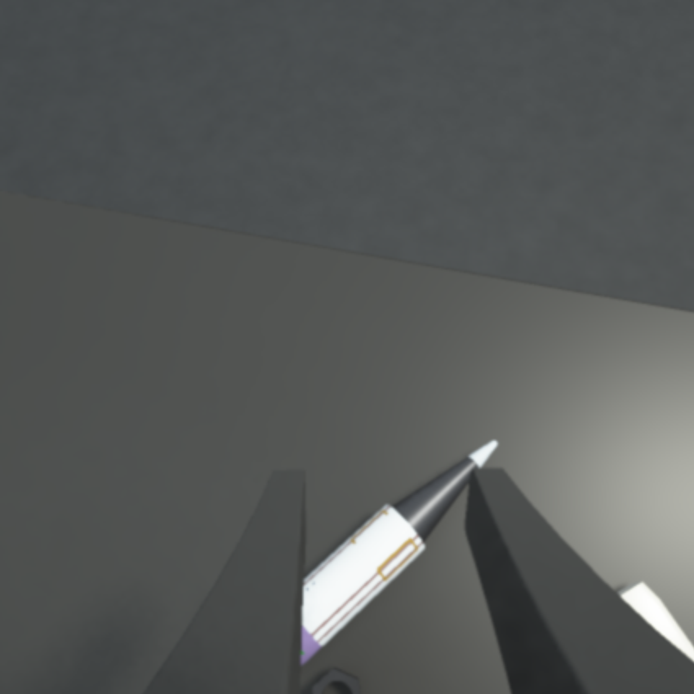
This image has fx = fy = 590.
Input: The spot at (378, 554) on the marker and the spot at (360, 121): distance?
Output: 131.5 cm
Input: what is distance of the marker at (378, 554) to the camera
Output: 16.6 cm
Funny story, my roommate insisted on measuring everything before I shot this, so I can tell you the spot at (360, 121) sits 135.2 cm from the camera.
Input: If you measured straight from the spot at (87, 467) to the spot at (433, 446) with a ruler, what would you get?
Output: 11.6 cm
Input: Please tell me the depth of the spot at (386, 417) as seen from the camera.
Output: 20.1 cm
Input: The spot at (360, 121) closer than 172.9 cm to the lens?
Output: yes
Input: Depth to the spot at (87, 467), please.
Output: 19.7 cm
